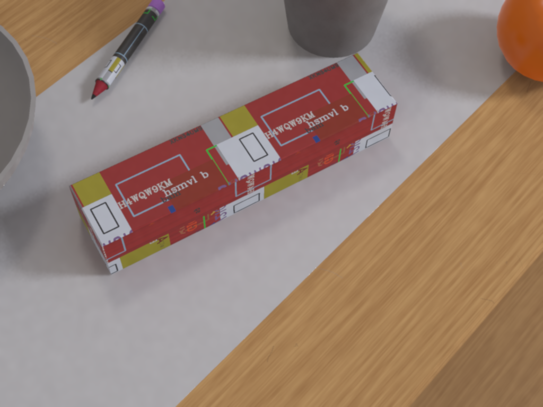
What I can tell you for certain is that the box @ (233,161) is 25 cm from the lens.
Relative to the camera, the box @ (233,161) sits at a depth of 25 cm.
